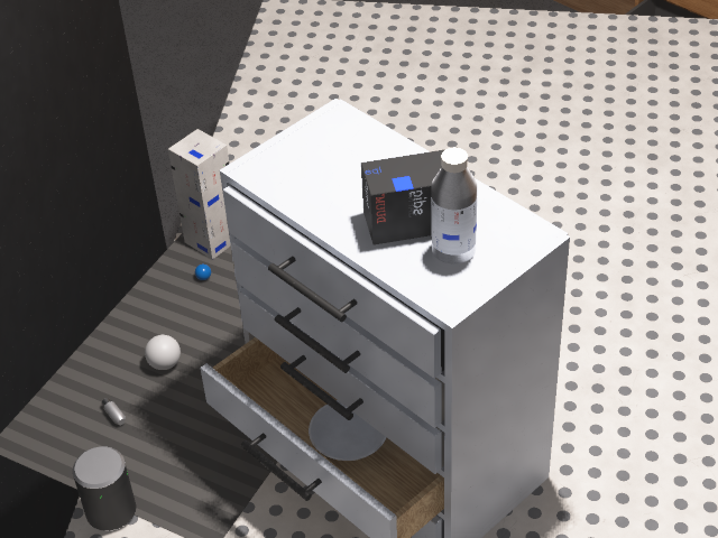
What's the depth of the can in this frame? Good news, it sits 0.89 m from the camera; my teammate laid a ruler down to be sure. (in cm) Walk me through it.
Depth ~ 89.0 cm (given)
Answer: 89.0 cm
